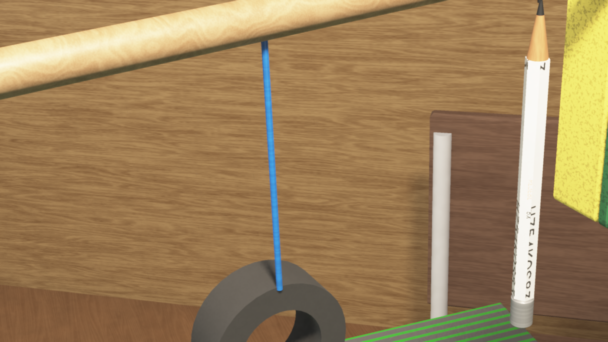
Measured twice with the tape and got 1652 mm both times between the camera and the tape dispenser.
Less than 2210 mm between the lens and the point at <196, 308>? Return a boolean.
False

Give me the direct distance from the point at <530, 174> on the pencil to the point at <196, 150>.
The distance is about 2070 mm.

